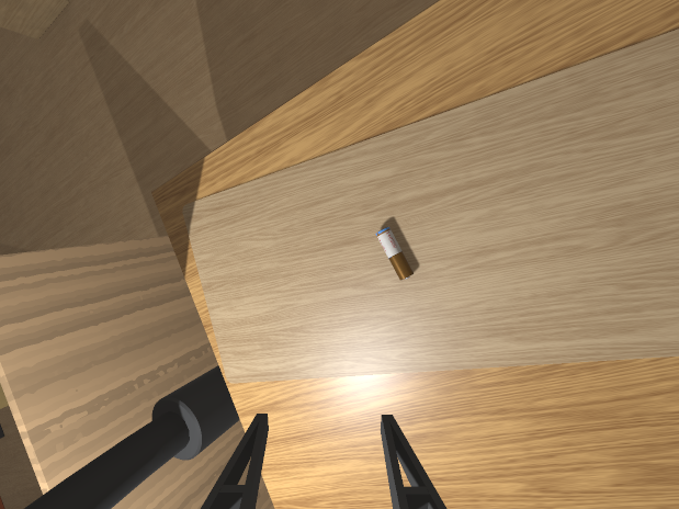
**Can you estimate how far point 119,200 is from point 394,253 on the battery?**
142.9 cm

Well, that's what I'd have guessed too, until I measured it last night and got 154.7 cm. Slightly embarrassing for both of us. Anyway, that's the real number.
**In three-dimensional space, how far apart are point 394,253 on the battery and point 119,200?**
154.7 cm

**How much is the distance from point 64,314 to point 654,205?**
77.3 cm

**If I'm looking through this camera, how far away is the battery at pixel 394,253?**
39.4 cm

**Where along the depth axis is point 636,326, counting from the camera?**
33.7 cm

